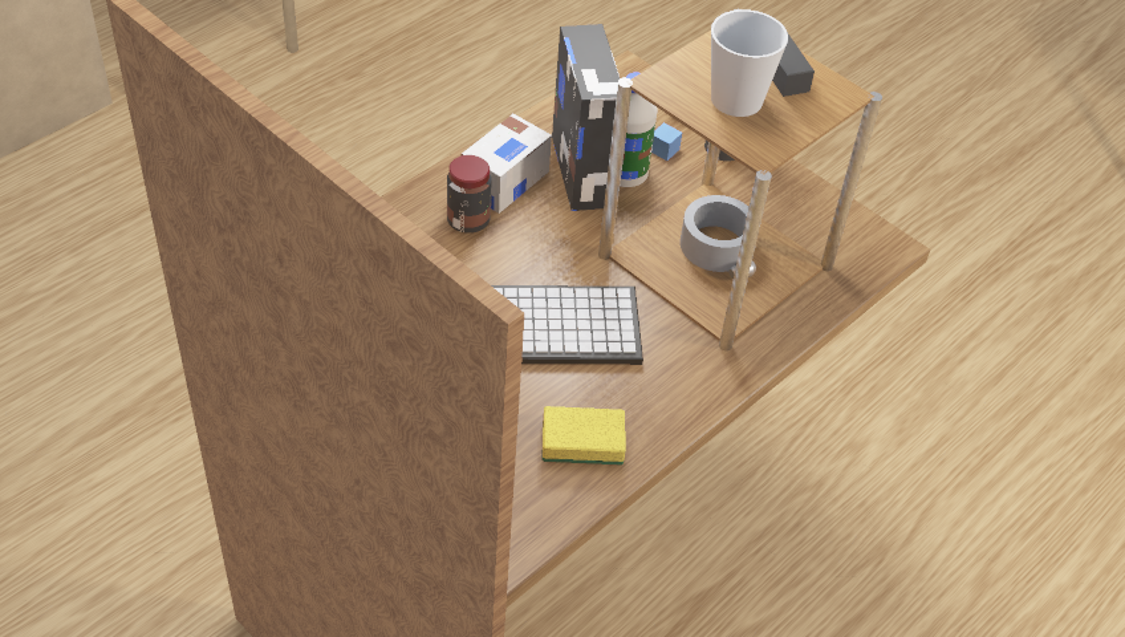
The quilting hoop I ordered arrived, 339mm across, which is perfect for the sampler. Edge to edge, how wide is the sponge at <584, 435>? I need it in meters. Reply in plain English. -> The sponge at <584, 435>: about 0.07m.
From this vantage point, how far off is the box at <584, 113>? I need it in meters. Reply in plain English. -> Roughly 1.93m from the viewpoint.
